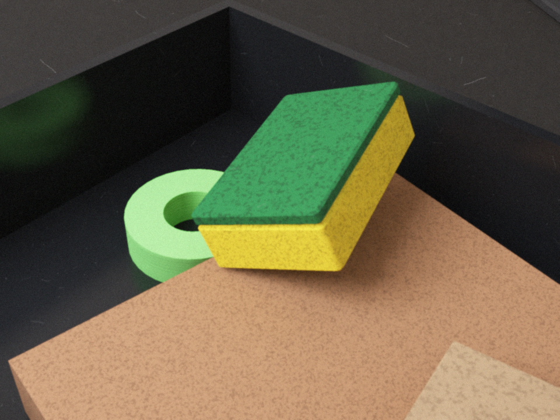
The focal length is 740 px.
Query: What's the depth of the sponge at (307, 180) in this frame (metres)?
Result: 0.294
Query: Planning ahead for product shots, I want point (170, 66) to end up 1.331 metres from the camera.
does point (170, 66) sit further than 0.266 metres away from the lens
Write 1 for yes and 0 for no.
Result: 1
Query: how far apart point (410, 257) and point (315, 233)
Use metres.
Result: 0.07
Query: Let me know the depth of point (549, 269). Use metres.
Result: 0.375
